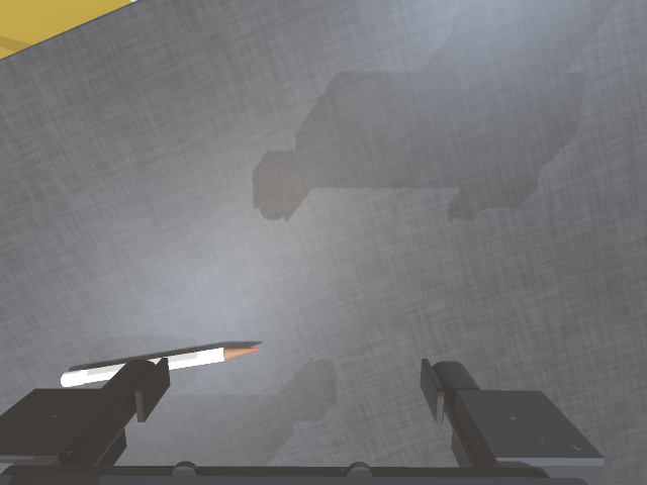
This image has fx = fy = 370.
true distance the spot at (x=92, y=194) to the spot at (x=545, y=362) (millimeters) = 289
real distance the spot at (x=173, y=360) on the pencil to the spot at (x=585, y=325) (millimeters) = 252
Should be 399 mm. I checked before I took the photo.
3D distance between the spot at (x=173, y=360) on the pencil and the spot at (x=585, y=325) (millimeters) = 399
